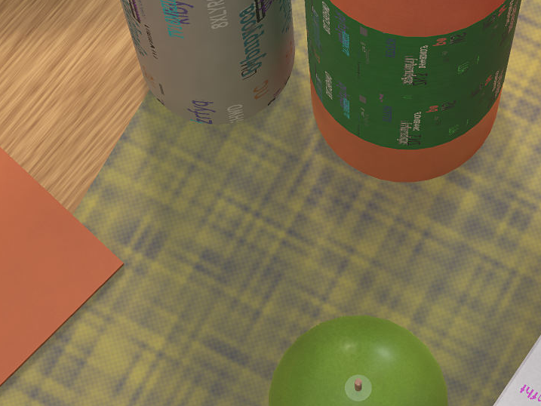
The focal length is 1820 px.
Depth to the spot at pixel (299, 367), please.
~65 cm
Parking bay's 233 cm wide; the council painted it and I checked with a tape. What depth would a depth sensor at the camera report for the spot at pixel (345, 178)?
~72.7 cm
